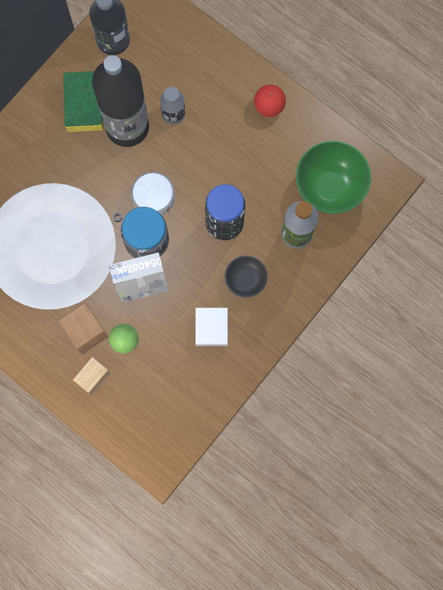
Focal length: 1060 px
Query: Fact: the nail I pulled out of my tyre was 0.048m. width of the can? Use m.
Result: 0.09 m or so.
